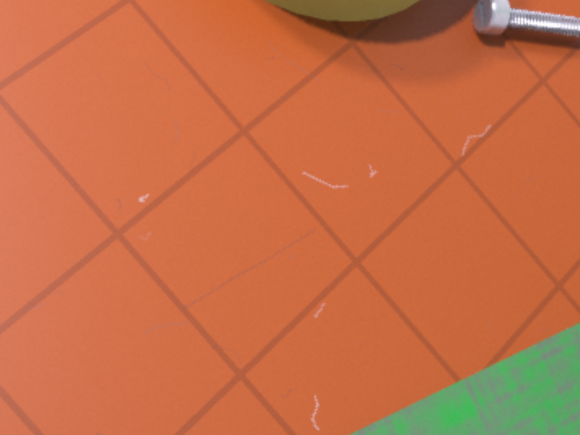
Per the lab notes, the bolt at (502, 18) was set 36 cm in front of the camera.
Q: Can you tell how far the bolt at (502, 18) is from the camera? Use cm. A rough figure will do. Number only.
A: 36
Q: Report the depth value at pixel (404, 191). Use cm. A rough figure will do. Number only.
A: 34
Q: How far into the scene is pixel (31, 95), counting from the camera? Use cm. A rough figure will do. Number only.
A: 29
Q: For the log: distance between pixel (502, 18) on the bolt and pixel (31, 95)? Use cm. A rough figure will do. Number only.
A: 18
